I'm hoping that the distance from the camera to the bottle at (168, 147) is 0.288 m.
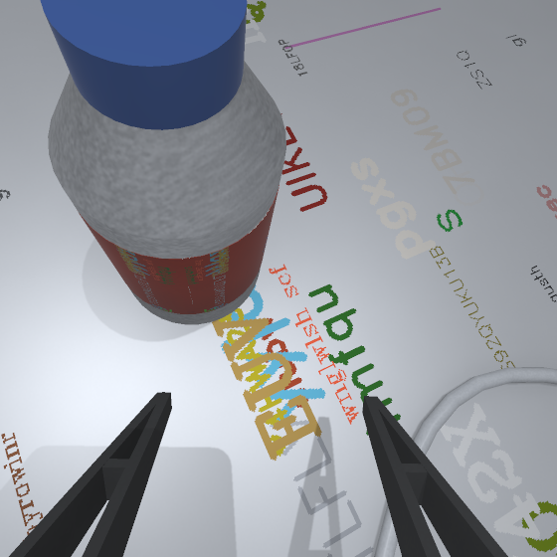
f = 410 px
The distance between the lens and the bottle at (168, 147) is 0.072 m.
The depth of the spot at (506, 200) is 0.189 m.
